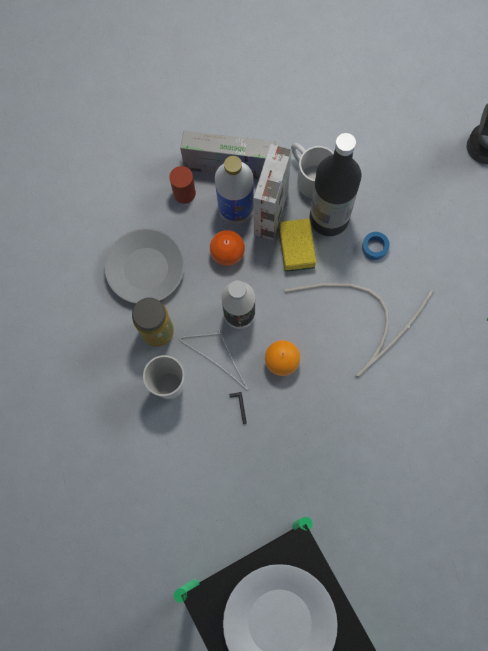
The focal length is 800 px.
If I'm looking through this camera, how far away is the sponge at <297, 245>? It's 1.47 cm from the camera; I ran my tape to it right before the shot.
About 1.47 m, going by the photo. Is 1.47 cm a typo?
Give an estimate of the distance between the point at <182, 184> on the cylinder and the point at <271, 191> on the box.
0.2 m
